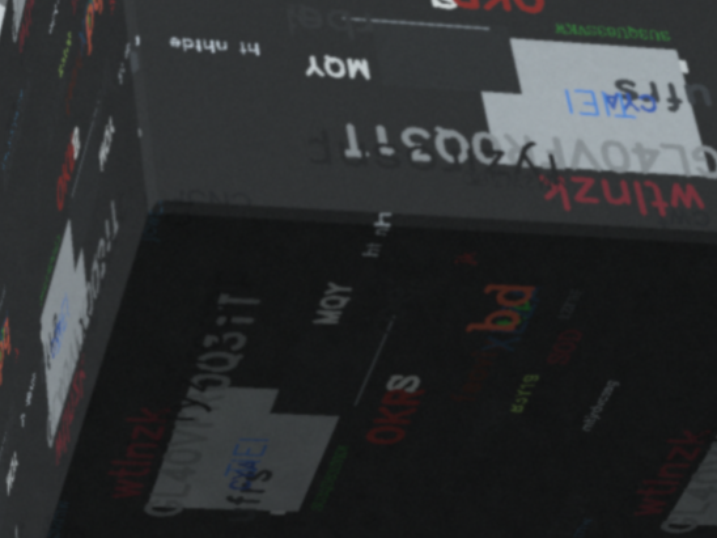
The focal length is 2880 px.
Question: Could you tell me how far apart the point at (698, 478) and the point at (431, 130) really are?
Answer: 2.2 inches

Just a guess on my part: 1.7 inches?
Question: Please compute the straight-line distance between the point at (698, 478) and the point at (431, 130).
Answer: 2.2 inches

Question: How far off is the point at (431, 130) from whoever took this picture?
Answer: 10.4 inches

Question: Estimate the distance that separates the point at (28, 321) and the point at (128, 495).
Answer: 1.2 inches

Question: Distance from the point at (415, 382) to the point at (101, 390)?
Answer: 1.2 inches

